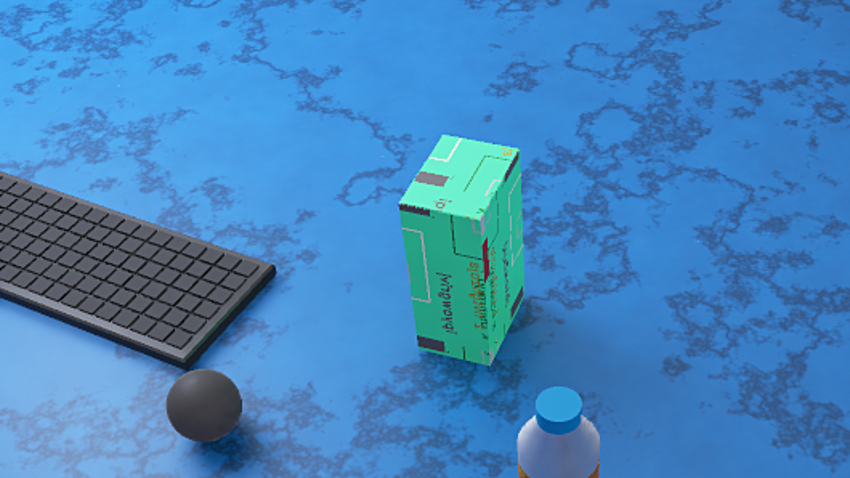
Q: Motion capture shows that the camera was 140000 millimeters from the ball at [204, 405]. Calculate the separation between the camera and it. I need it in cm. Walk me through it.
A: 140000 millimeters can't be right, so I'll go by the picture.
Physical size ≈ 5.4 cm
Endpoints: (167, 405), (241, 405)
Size in pixels = 241 - 167 = 74 px
Focal length ≈ 1110 px
Depth = focal length * physical size / size in pixels = 1110 * 5.4 / 74 = 81.0 cm
